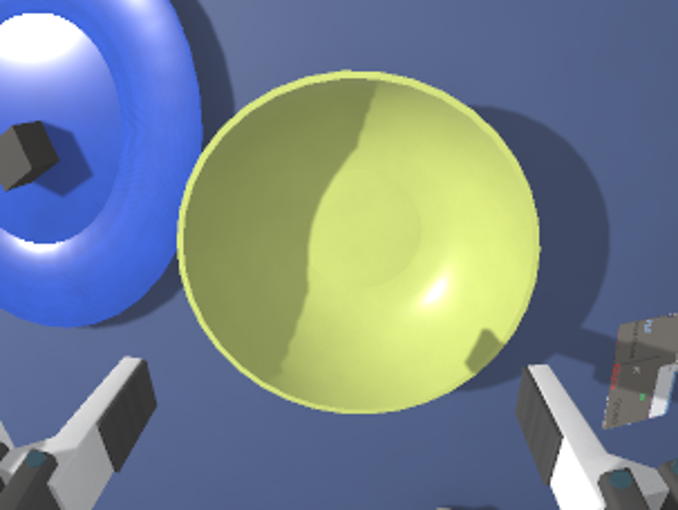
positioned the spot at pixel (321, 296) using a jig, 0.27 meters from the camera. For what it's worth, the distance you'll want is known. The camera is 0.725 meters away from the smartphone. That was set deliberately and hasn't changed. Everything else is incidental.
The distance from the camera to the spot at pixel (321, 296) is 0.27 meters.
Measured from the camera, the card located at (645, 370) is 0.281 meters away.
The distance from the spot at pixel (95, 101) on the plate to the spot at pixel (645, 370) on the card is 0.385 meters.
